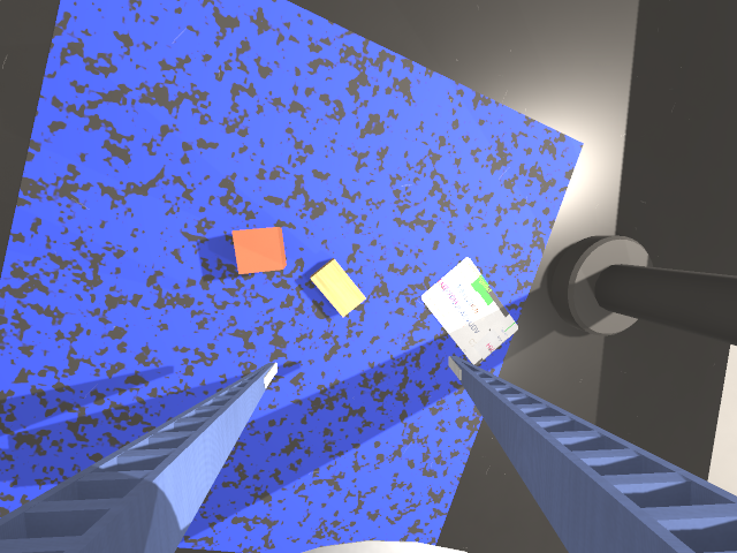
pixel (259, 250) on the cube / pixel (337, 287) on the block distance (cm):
6.2
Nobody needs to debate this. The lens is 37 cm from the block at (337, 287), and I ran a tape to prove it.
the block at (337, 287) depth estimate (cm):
37
